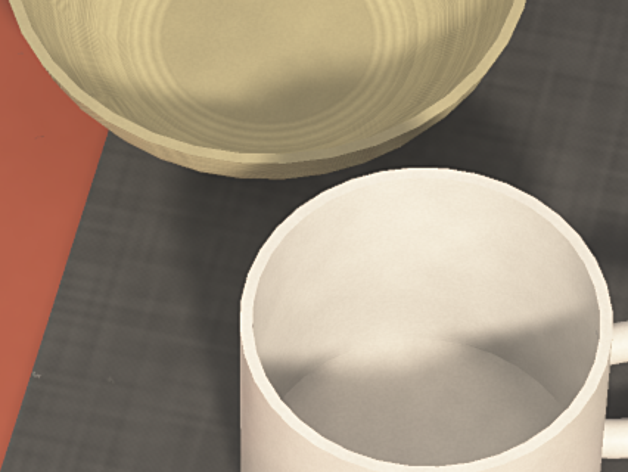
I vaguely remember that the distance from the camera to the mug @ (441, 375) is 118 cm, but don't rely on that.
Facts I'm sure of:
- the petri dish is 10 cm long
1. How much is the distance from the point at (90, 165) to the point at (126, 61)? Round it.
3 cm
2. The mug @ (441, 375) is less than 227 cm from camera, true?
Yes
